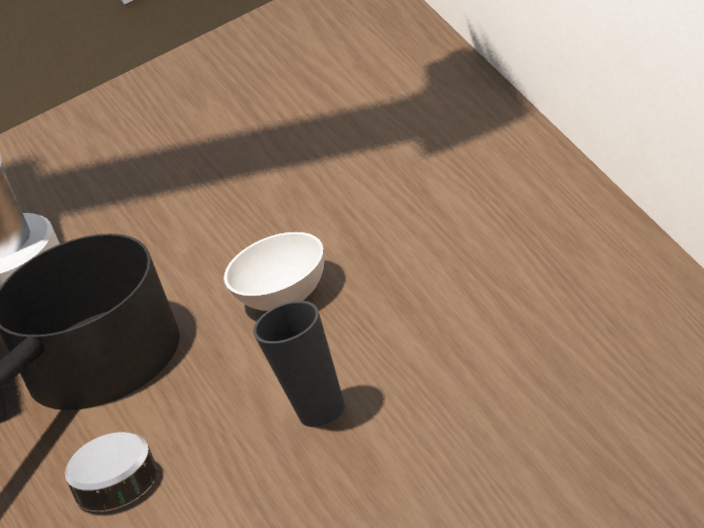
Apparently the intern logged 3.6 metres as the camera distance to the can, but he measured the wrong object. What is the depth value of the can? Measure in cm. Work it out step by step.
True span ≈ 8.3 cm
Edge pixels: (71, 489), (151, 454)
Apparent span = √((151 − 71)² + (489 − 454)²) = 87 px
Focal length ≈ 3800 px
Distance = focal length × true span / apparent span = 3800 × 8.3 / 87 = 362.5 cm
